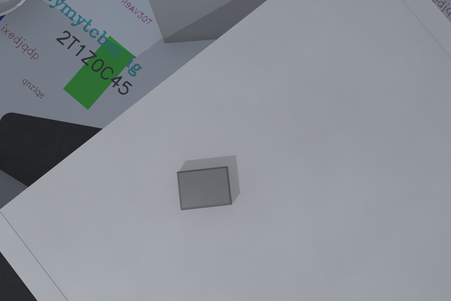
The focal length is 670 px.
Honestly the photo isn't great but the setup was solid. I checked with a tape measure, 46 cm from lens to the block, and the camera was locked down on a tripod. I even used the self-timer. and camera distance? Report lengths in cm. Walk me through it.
Distance from the camera = 46.0 cm, as given
So the depth is 46.0 cm.
